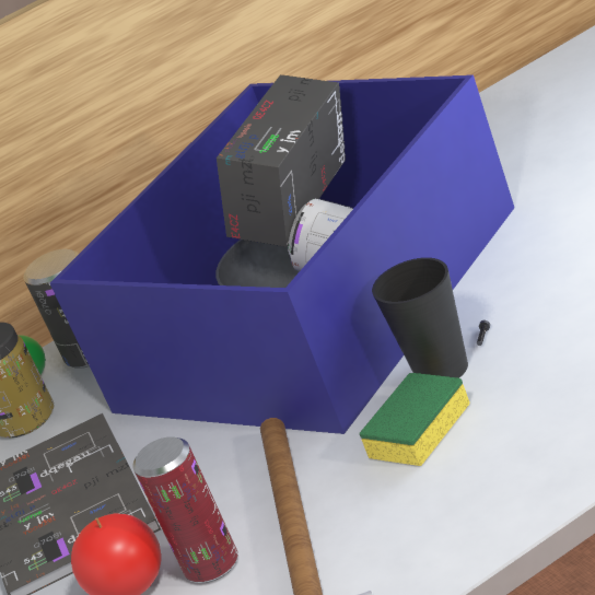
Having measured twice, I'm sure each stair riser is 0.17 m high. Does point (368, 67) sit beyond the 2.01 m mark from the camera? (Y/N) Y.
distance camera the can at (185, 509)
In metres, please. The camera is separated from the can at (185, 509) by 1.61 m.
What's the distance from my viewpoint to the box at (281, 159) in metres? The range from the camera to the box at (281, 159) is 1.84 m.
